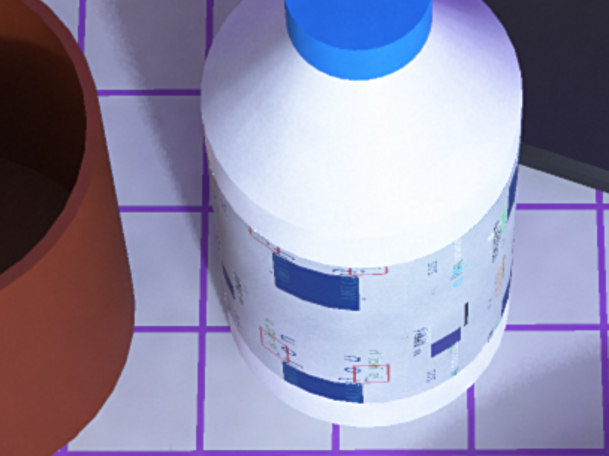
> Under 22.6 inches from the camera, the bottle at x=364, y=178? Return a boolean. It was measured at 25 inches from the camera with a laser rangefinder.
False.
